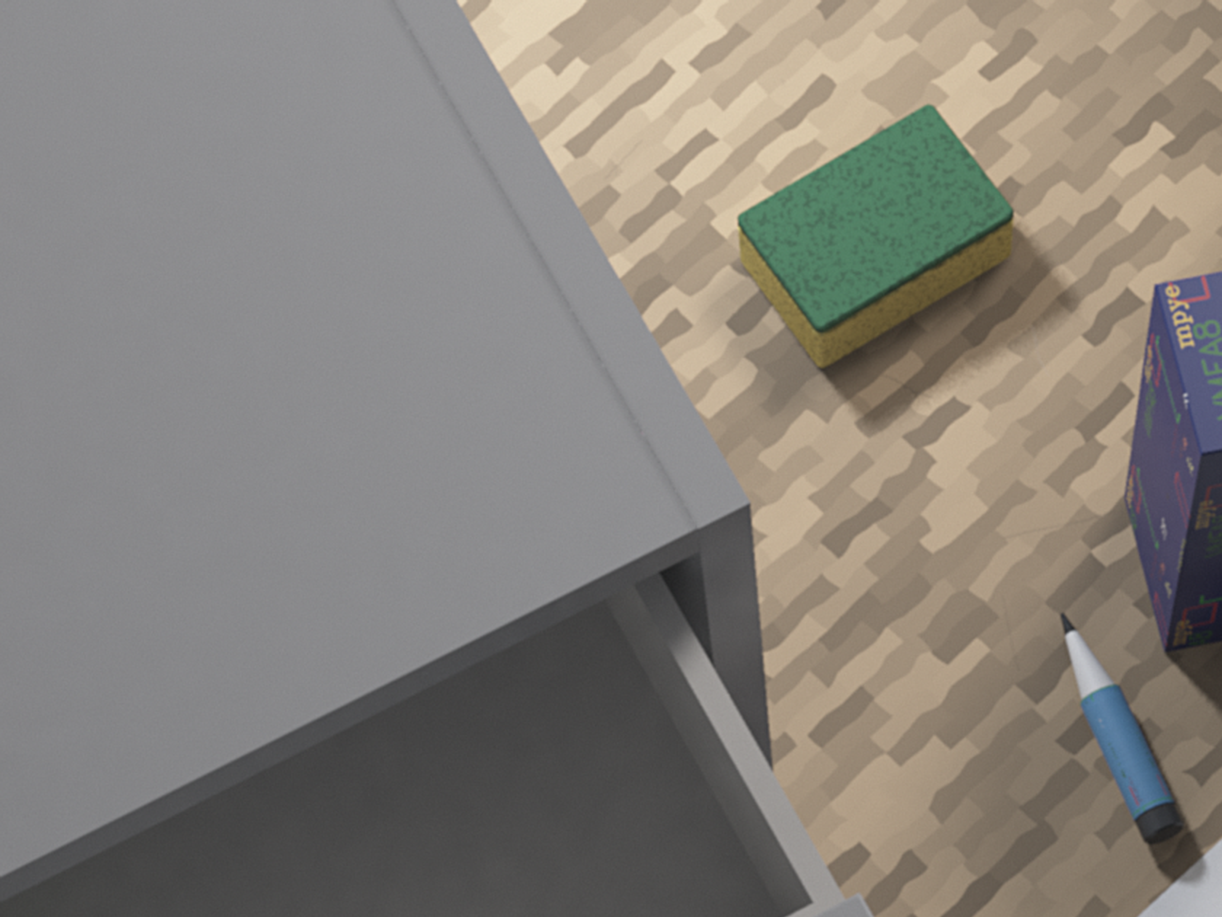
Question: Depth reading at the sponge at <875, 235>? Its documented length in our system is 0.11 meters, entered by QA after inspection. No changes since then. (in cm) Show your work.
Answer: Real span ≈ 11.0 cm (your figure)
Endpoints: (768, 298), (983, 169)
Apparent span = √((983 - 768)² + (298 - 169)²) = 251 px
Focal length ≈ 3770 px
Distance = focal length × real span / apparent span = 3770 × 11.0 / 251 = 165.2 cm
